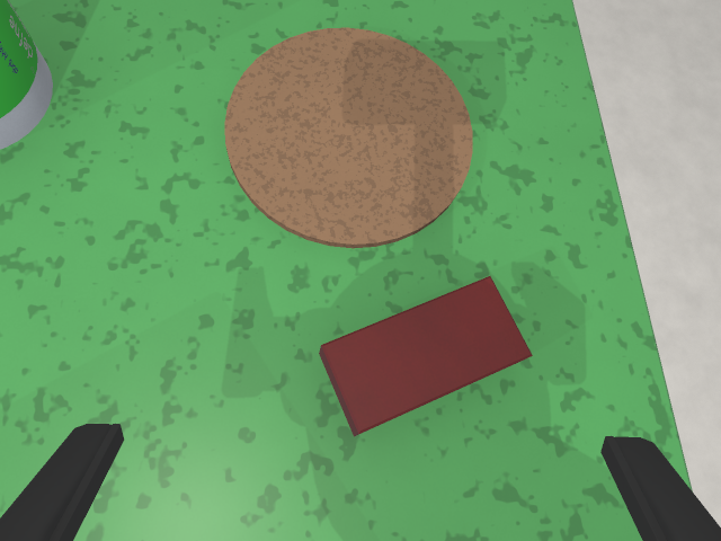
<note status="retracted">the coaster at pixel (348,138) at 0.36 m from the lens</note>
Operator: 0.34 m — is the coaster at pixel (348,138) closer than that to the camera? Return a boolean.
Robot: true
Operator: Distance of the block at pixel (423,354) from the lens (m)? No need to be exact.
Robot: approximately 0.19 m
